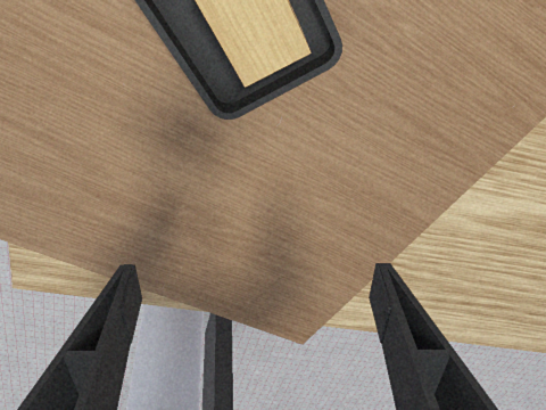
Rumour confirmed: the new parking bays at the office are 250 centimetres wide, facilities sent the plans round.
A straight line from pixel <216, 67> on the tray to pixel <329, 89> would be 7.9 centimetres long.
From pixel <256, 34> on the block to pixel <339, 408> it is 232.7 centimetres.
